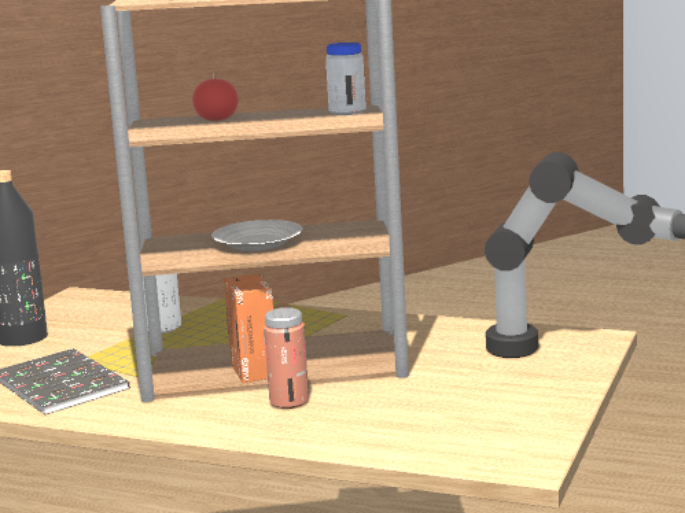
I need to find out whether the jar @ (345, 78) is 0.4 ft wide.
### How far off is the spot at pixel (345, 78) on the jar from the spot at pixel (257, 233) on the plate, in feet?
1 ft

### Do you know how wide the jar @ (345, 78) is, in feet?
0.2 ft

